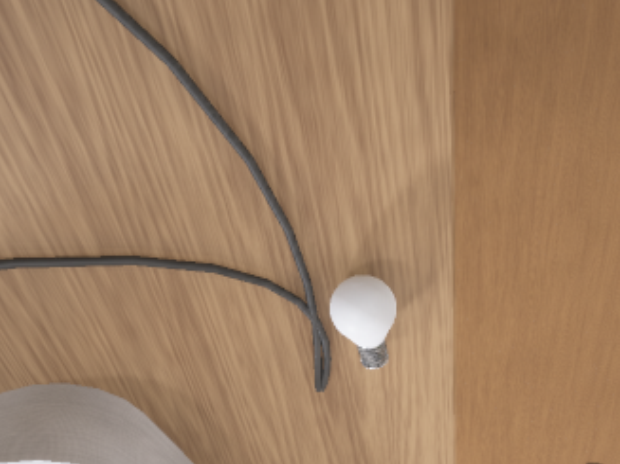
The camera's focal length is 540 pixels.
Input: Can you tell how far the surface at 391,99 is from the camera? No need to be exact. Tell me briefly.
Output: Seen from the camera, the surface at 391,99 lies at a depth of 19 centimeters.
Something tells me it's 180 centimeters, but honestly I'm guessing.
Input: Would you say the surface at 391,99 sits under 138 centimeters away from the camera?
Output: Yes.
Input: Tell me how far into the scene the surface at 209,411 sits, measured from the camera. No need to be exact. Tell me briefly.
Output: The distance between the lens and the surface at 209,411 is 24 centimeters.
